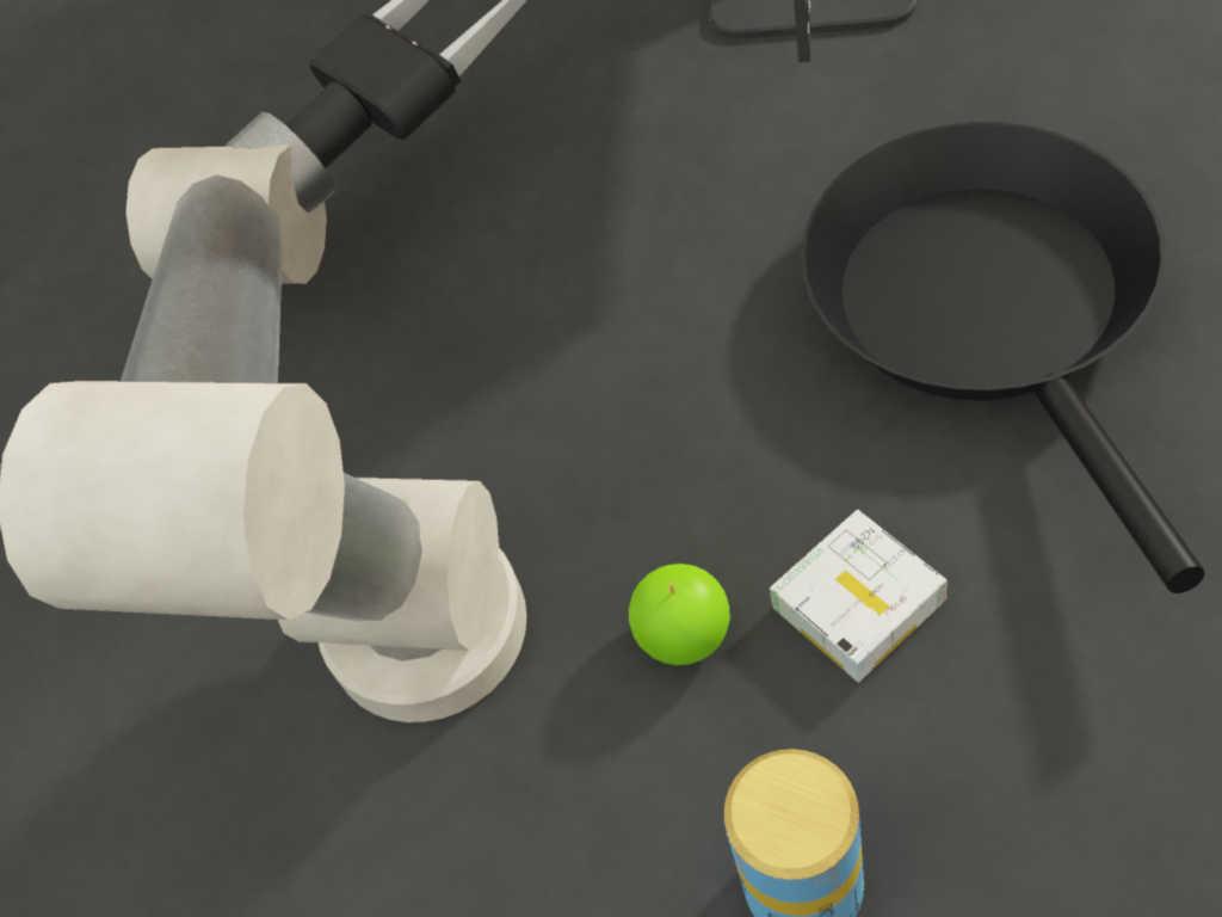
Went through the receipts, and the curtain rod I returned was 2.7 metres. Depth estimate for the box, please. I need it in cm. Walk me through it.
Real size: about 8.2 cm
Edge pixels: (809, 639), (906, 548)
Apparent size = sqrt((906 - 809)^2 + (639 - 548)^2) = 133 px
Focal length: about 1440 px
Distance = focal length * real size / apparent size = 1440 * 8.2 / 133 = 88.8 cm
